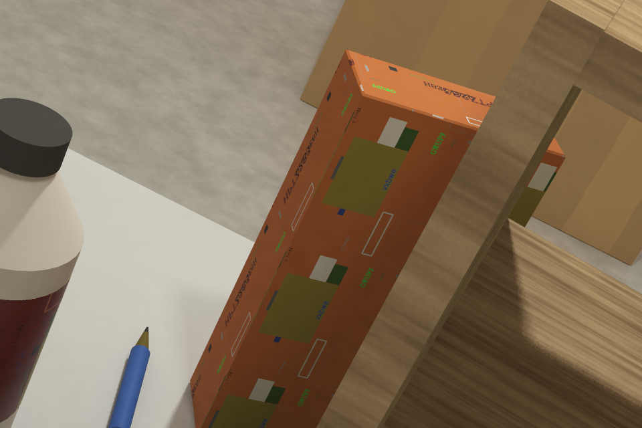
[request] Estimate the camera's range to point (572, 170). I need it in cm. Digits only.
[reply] 260.7
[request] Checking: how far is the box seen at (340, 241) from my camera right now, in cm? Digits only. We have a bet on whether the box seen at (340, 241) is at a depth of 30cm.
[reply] 53.2
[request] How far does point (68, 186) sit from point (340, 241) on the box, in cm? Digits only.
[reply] 21.9
